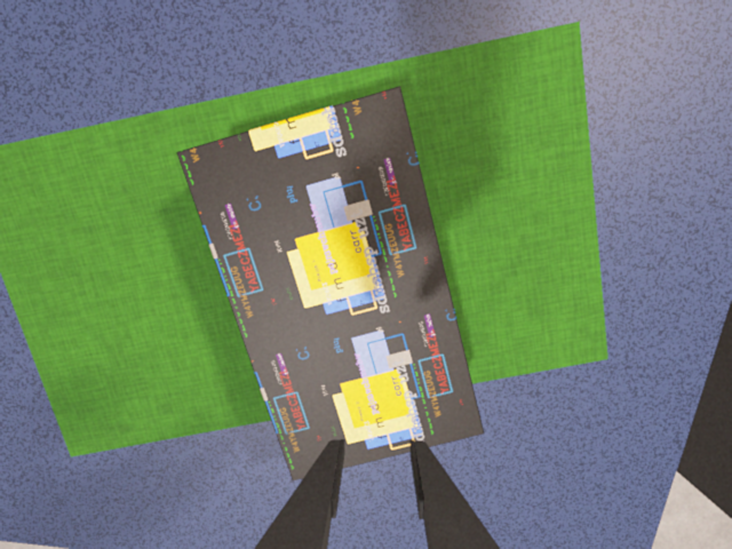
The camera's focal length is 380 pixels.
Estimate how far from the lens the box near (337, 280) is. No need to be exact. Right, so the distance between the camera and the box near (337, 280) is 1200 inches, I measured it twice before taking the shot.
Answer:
About 8 inches, going by the photo. Is 1200 inches a typo?
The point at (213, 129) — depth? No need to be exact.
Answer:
10 inches.
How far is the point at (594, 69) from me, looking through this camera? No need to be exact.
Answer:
10 inches.
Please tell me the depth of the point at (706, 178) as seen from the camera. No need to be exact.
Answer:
10 inches.
